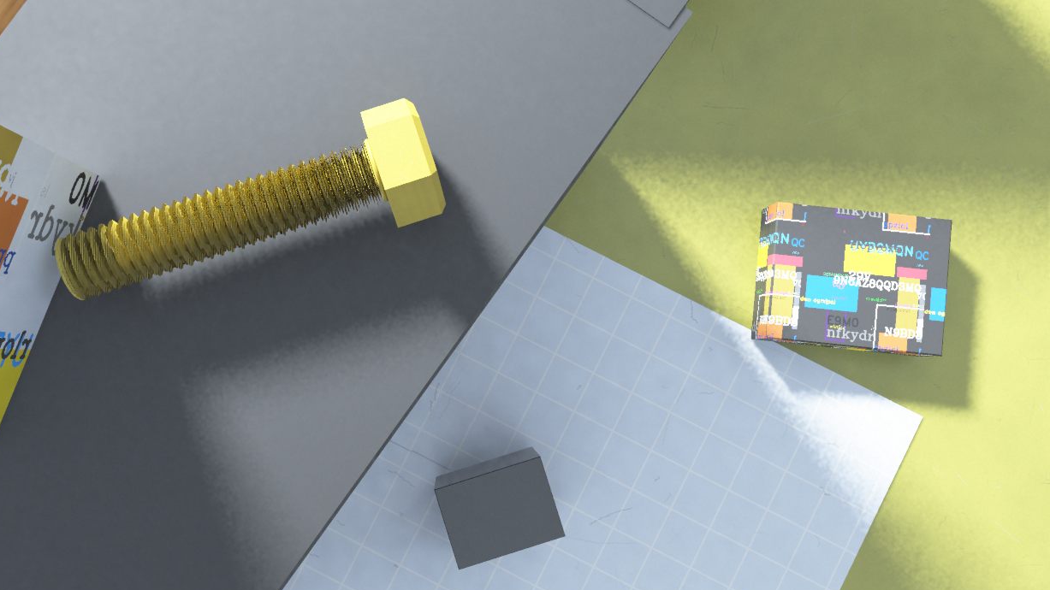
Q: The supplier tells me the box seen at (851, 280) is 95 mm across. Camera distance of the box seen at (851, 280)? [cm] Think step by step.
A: Physical size = 9.5 cm (as stated)
Endpoints: (756, 269), (946, 289)
Size in pixels = √((946 − 756)² + (289 − 269)²) = 191 px
Focal length ≈ 1010 px
Depth = focal length × physical size ÷ size in pixels = 1010 × 9.5 ÷ 191 = 50.2 cm
